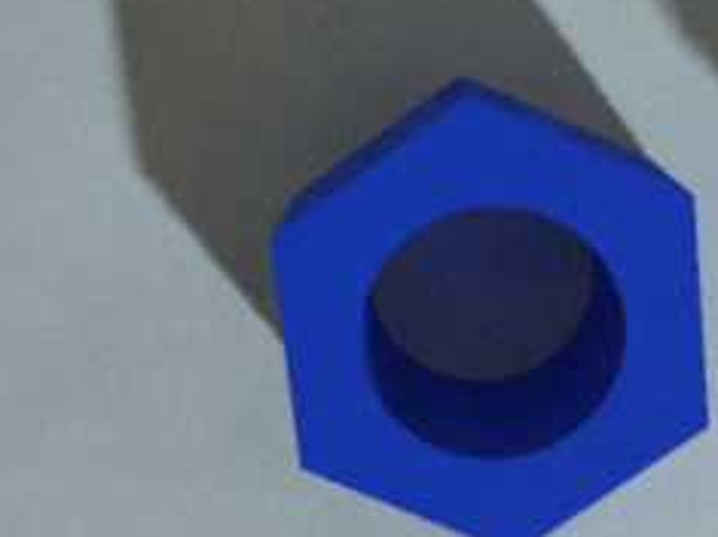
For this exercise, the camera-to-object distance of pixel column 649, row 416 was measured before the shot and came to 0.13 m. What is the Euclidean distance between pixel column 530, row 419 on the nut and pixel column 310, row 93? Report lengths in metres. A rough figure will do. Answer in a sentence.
It comes to 0.05 m.
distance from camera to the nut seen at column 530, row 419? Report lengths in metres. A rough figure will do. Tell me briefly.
Depth: 0.14 m.
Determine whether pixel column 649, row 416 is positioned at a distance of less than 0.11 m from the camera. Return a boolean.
false
